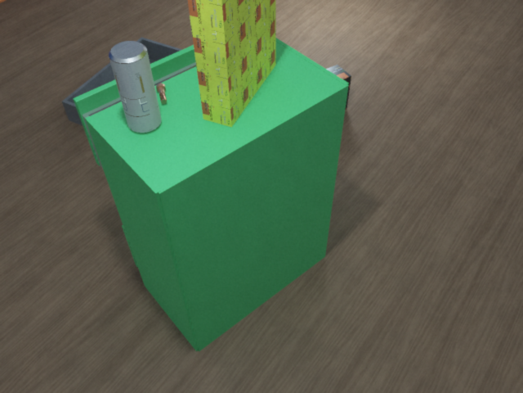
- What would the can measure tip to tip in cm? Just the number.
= 13.8
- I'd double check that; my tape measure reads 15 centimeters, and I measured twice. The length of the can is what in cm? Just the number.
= 15
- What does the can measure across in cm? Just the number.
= 5.4
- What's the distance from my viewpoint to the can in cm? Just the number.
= 79.1
